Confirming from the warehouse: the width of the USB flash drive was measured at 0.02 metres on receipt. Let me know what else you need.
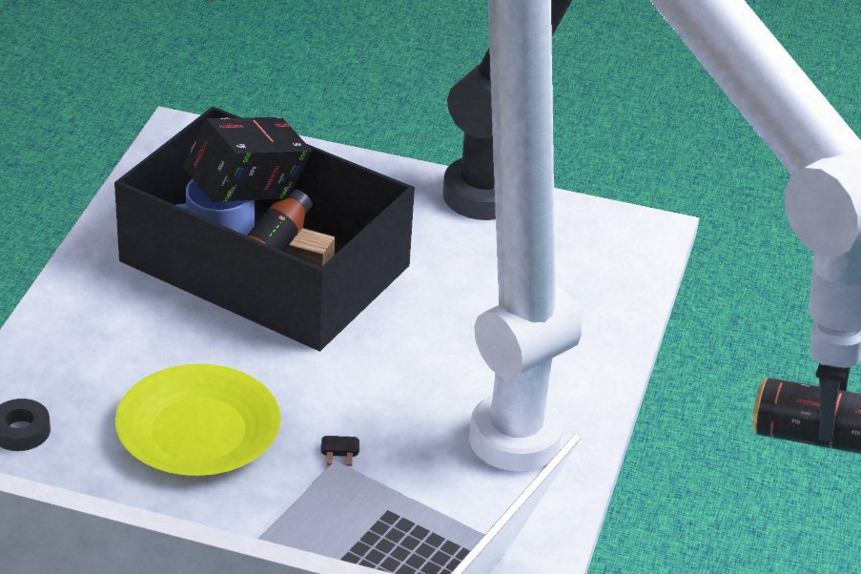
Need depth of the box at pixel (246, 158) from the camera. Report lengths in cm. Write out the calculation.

True size ≈ 9.7 cm
Endpoints: (246, 117), (249, 199)
Size in pixels = √((249 - 246)² + (199 - 117)²) = 82 px
Focal length ≈ 1980 px
Distance from the camera = focal length × true size / size in pixels = 1980 × 9.7 / 82 = 234.2 cm
